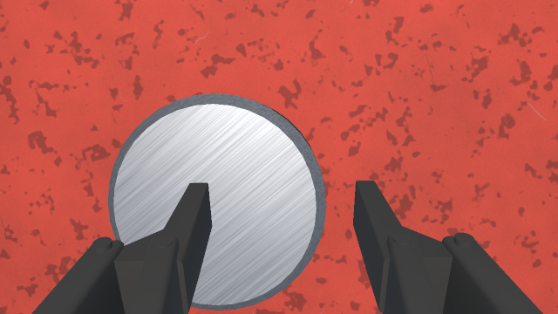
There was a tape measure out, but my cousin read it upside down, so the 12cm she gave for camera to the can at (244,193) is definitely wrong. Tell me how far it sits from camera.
about 15.8cm

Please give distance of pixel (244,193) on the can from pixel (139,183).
about 4cm

